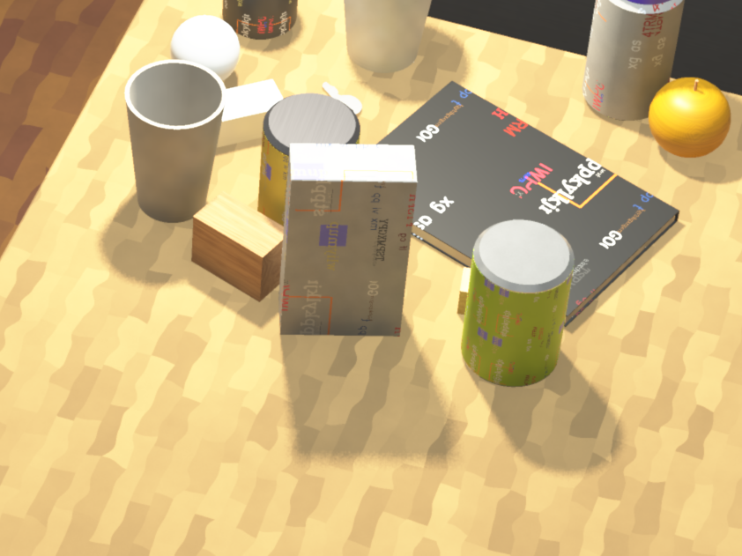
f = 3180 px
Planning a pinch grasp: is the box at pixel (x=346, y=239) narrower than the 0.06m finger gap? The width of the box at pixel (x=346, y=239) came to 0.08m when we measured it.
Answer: no
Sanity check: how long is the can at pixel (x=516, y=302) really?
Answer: 0.11m
